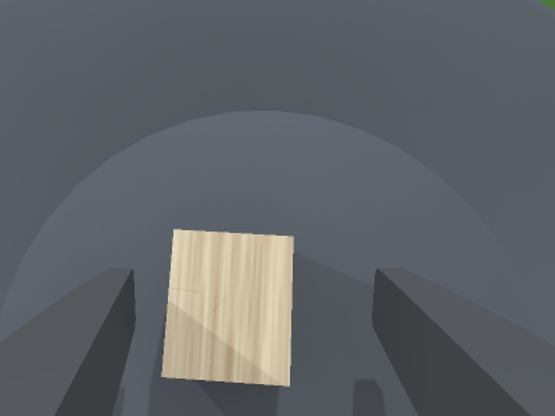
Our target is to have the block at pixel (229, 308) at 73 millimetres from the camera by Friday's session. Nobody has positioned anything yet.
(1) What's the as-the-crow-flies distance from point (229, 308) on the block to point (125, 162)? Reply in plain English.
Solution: Taking depth into account, point (229, 308) on the block and point (125, 162) are 58 millimetres apart.
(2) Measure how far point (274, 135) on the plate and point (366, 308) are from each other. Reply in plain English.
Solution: Measured point to point, point (274, 135) on the plate and point (366, 308) are 58 millimetres apart.
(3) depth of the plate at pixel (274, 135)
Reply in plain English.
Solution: The z-distance from the camera to the plate at pixel (274, 135) is 161 millimetres.
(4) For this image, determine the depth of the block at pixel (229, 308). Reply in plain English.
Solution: The camera sees the block at pixel (229, 308) at a depth of 128 millimetres.
